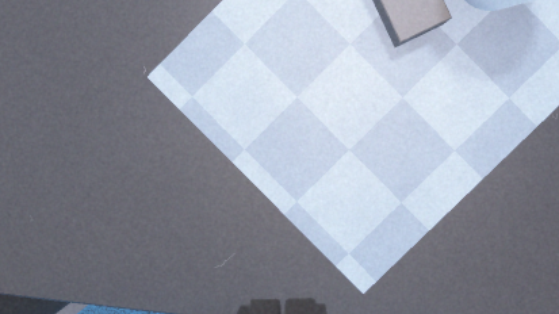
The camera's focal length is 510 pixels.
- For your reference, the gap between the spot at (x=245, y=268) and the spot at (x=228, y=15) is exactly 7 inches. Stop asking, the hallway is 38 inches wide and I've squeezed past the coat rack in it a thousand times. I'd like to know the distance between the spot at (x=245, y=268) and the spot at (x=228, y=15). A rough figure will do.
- 7 inches
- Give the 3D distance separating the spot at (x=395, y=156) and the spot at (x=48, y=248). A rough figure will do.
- 10 inches
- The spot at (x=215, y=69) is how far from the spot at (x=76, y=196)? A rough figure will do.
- 5 inches
